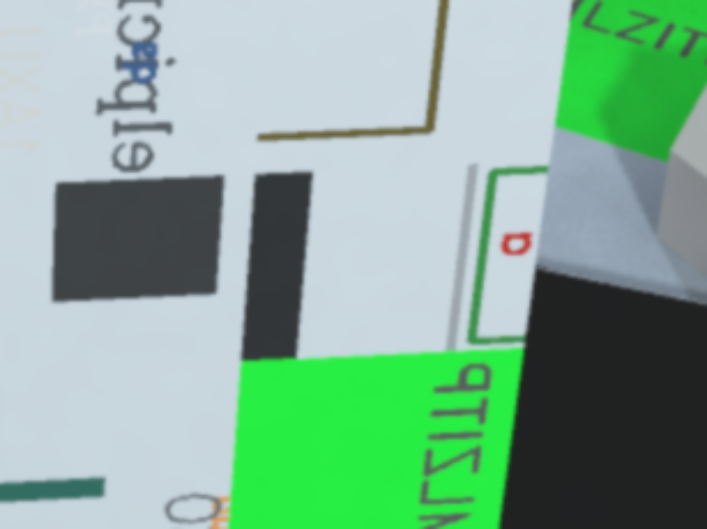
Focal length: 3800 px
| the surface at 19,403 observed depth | 44.9 centimeters. |
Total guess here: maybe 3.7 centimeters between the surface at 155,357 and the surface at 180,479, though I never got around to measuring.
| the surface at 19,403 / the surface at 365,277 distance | 4.4 centimeters. |
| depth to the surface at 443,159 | 43.6 centimeters. |
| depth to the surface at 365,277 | 44.5 centimeters. |
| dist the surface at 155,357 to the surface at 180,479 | 2 centimeters. |
